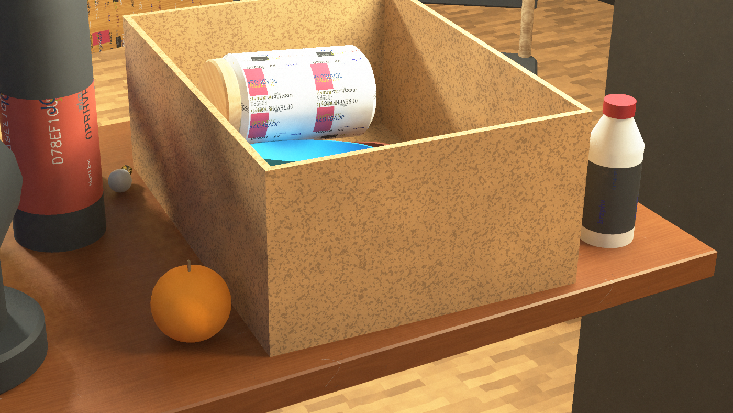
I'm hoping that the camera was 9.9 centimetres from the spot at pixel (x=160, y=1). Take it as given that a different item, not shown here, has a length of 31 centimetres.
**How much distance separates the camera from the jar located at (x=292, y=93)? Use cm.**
~120.5 centimetres

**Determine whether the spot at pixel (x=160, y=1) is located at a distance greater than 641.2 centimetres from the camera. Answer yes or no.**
no

